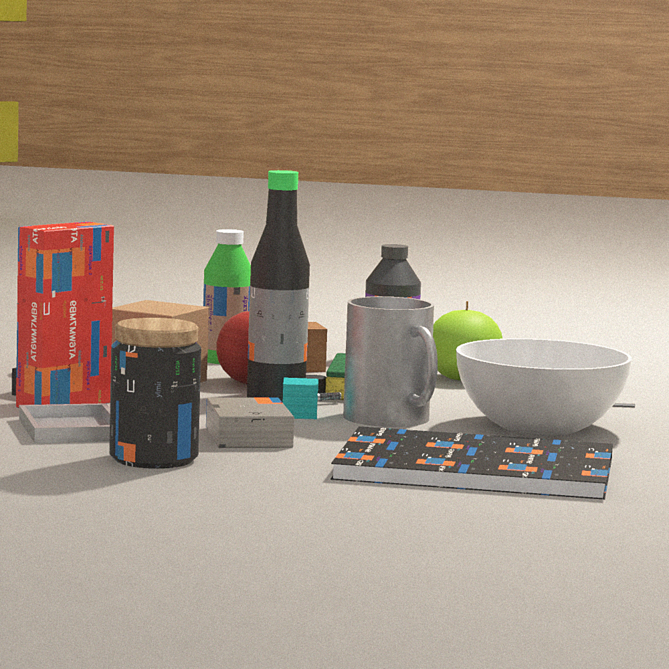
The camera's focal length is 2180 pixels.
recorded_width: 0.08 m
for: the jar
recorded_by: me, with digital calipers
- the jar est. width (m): 0.08
